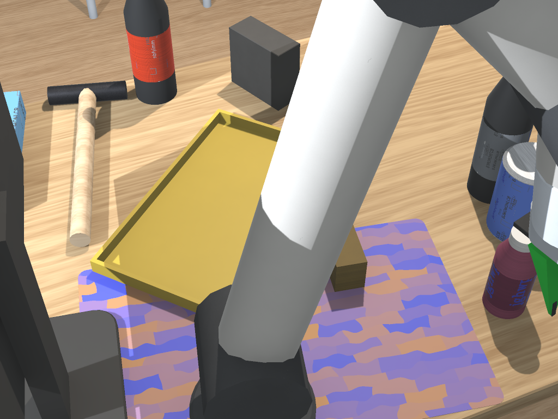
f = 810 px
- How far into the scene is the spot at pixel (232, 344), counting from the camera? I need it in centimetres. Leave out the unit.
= 68
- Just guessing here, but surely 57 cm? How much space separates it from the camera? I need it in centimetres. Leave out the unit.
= 68
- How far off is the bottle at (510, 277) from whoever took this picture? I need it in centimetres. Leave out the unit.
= 85.9
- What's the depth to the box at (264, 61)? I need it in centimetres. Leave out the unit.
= 112.4
